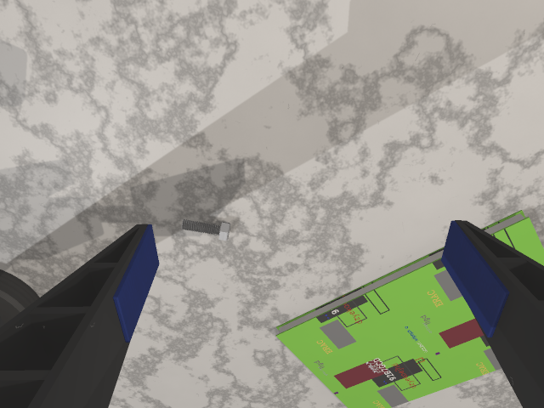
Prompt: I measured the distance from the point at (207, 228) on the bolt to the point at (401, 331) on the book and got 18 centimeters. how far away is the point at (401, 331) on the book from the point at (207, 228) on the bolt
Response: 18 centimeters.

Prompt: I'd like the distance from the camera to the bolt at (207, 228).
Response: 27.8 centimeters.

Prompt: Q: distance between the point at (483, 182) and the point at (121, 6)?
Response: 24.7 centimeters.

